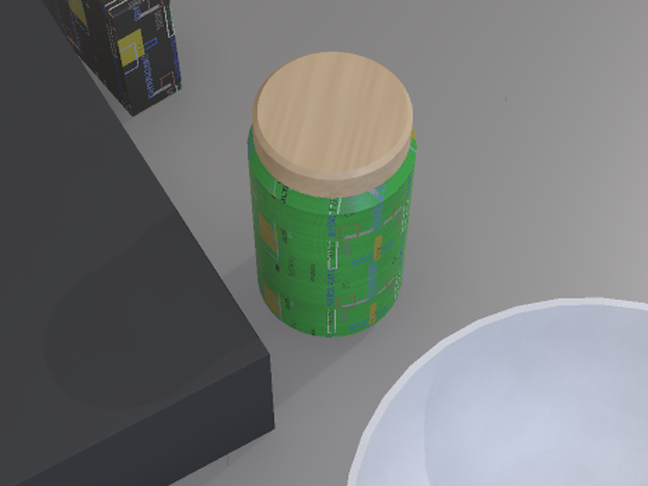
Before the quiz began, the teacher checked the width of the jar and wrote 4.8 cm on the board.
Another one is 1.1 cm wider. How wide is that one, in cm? 5.9
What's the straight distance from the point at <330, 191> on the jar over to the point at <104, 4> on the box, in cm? 13.2
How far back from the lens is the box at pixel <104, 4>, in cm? 44.6
